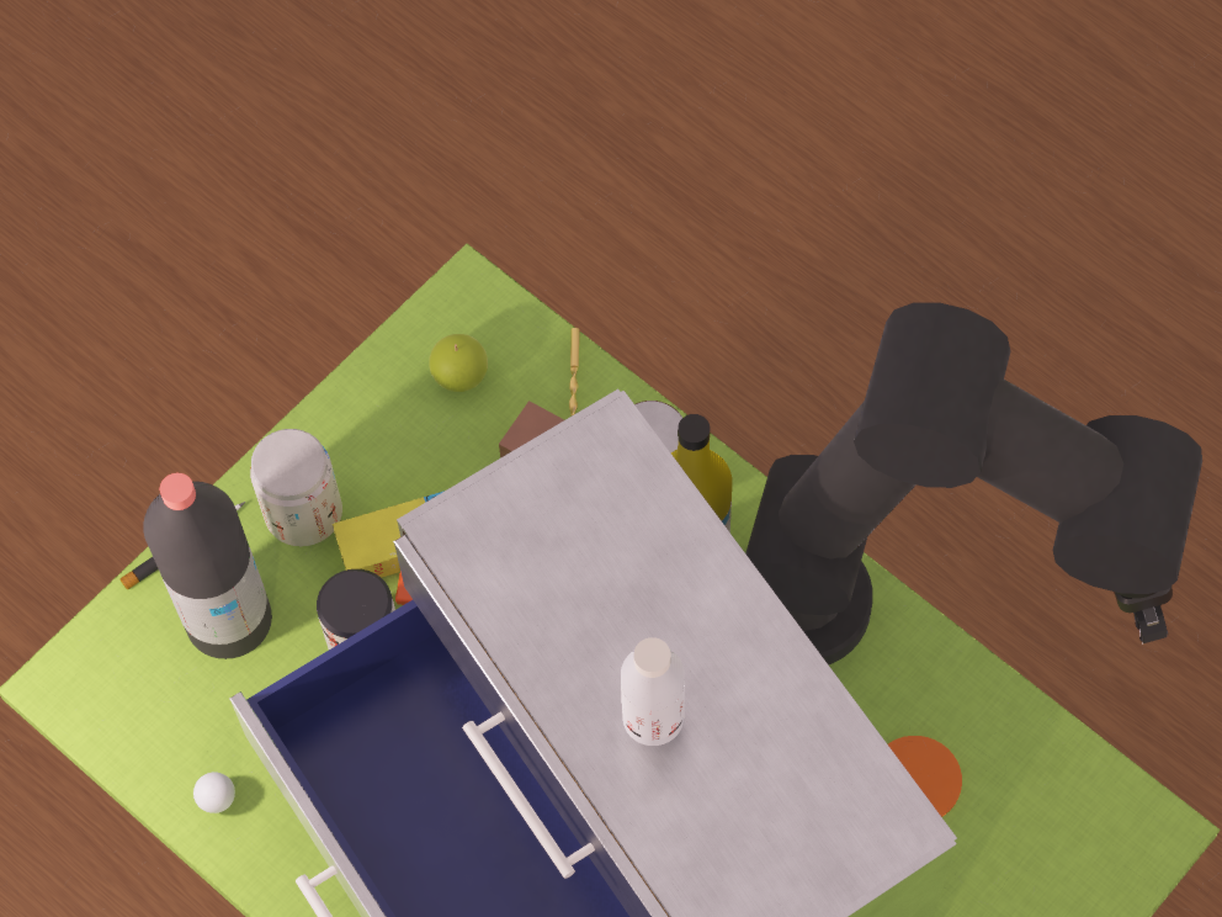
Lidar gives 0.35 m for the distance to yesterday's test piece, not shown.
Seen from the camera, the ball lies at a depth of 2.6 m.
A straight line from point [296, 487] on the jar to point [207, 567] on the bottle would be 0.2 m long.
